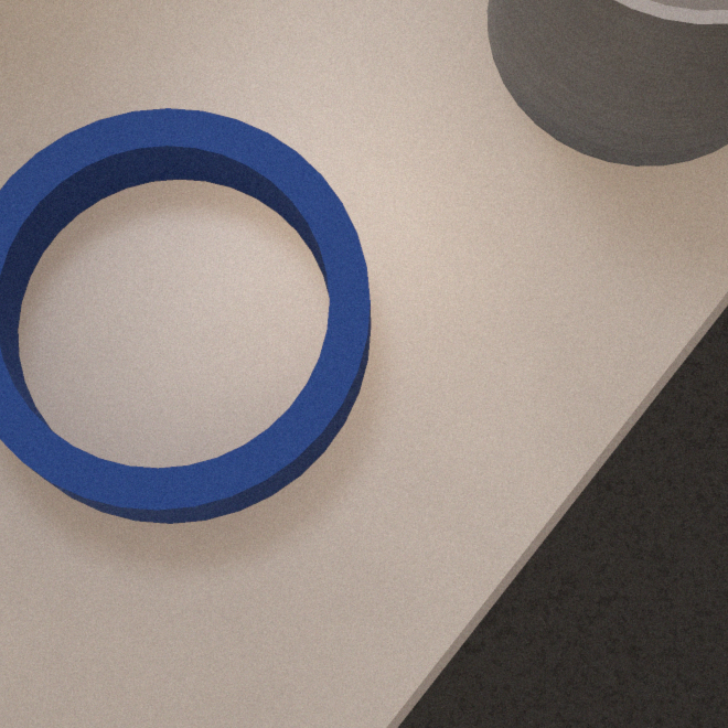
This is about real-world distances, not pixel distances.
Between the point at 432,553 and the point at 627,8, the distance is 135 mm.
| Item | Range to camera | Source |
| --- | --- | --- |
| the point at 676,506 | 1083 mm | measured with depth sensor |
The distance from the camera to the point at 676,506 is 1083 mm.
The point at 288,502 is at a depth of 391 mm.
